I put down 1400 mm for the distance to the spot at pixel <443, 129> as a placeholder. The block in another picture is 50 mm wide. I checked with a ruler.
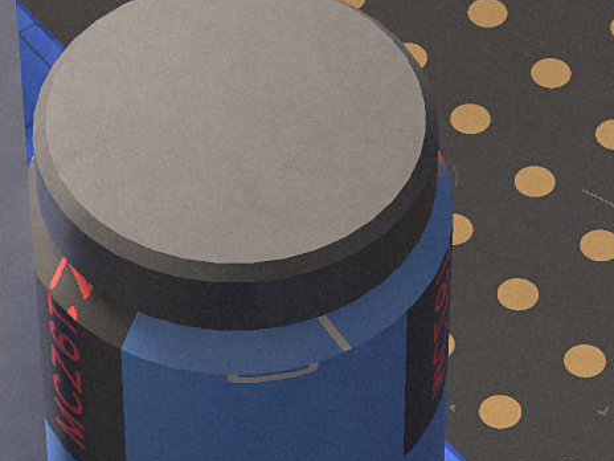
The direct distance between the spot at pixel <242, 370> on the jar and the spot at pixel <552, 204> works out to 1254 mm.
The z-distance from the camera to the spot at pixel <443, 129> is 1969 mm.
